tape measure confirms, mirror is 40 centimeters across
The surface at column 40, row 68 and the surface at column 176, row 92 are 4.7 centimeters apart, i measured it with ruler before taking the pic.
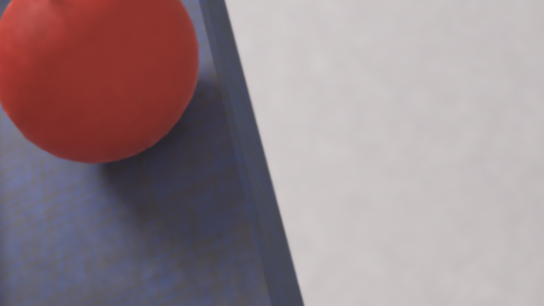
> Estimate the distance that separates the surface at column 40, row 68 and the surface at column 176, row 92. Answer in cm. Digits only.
4.7
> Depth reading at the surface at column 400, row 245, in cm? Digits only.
187.9
